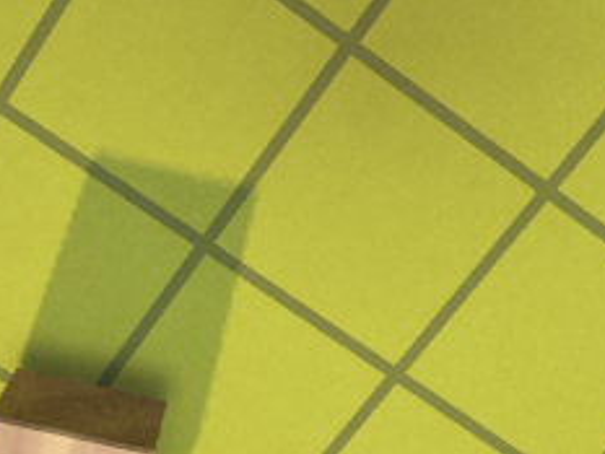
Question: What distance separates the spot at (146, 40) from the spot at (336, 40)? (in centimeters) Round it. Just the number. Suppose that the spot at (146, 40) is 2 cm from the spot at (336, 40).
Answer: 2

